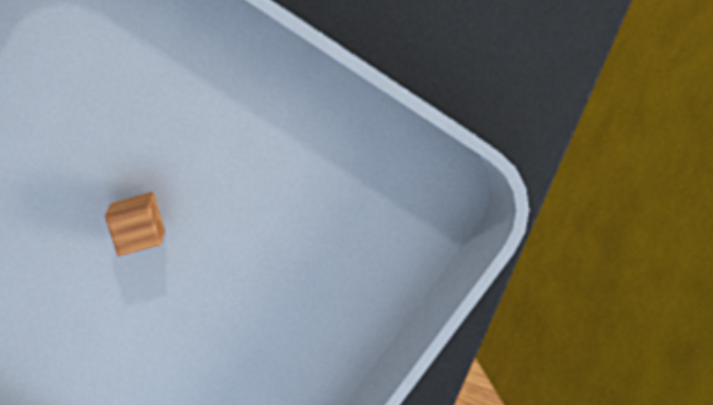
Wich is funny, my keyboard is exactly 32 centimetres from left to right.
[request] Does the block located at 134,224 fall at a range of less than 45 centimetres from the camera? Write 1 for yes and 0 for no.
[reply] 1
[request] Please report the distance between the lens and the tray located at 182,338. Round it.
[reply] 43 centimetres.
